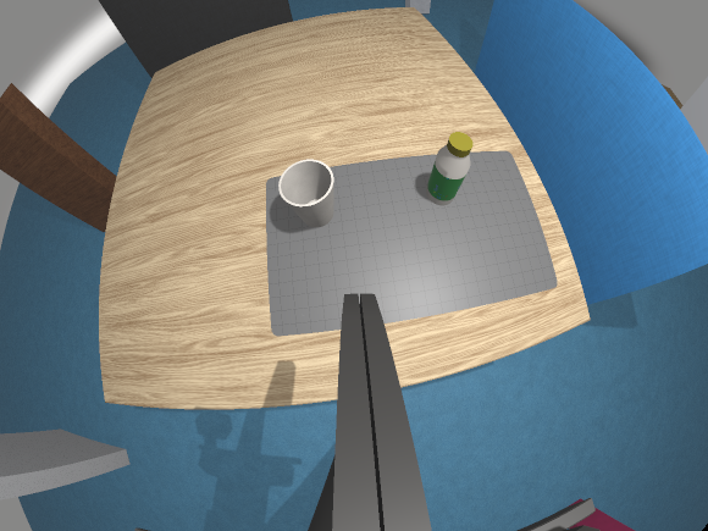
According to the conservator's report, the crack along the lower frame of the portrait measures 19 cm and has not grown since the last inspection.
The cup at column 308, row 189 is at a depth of 38.9 cm.
